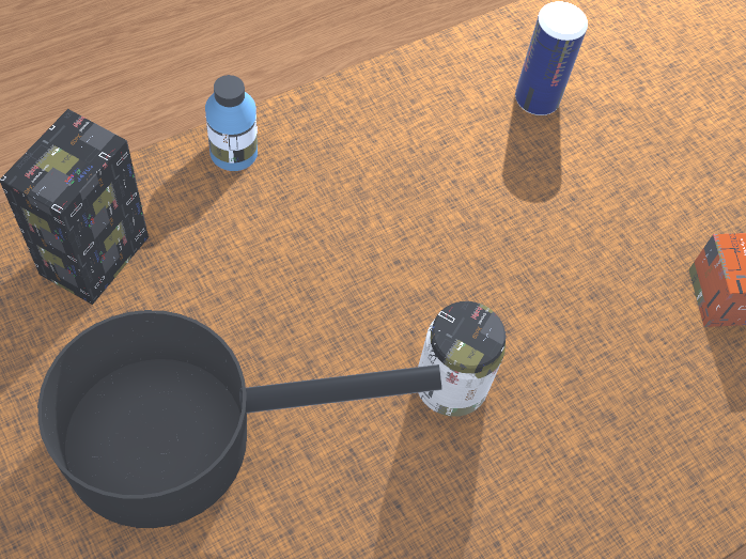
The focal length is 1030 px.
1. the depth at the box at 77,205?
883 mm
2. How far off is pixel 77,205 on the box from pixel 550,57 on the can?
511 mm
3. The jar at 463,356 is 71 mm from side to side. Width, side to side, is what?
71 mm
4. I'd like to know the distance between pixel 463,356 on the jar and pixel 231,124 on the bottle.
357 mm
